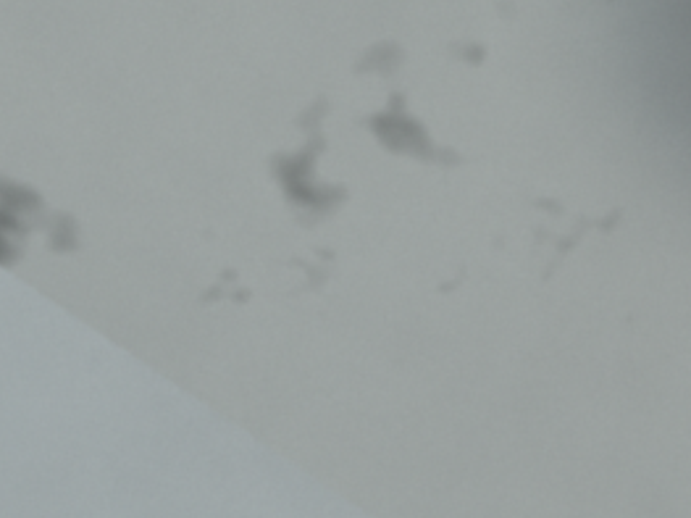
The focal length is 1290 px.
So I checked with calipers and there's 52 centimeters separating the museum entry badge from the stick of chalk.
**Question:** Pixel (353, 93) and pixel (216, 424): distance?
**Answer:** 10 centimeters

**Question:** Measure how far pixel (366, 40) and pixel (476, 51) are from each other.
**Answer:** 2 centimeters

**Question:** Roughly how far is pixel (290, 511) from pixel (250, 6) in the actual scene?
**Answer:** 14 centimeters

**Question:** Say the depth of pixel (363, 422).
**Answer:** 32 centimeters

